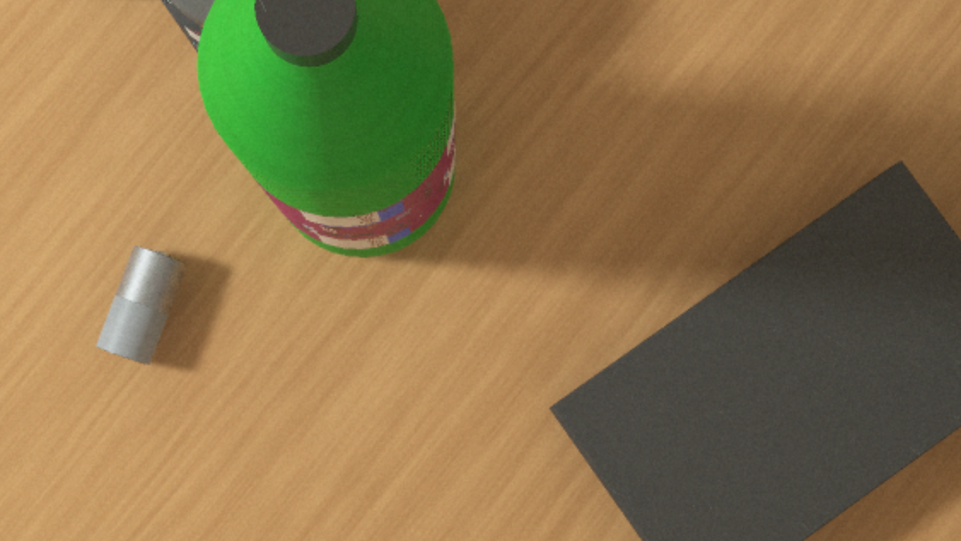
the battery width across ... 2.5 cm.
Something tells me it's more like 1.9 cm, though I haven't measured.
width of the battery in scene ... 2.5 cm.
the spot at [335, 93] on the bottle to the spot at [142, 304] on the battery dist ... 27.7 cm.
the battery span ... 5 cm.
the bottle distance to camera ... 54.4 cm.
